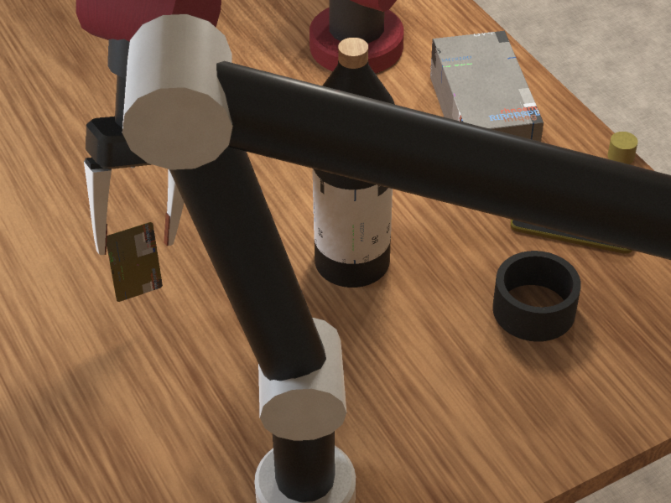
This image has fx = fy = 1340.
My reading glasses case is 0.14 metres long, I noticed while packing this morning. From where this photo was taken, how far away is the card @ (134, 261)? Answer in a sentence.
The distance from the camera to the card @ (134, 261) is 1.44 metres.

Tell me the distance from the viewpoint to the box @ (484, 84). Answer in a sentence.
The range from the camera to the box @ (484, 84) is 1.68 metres.

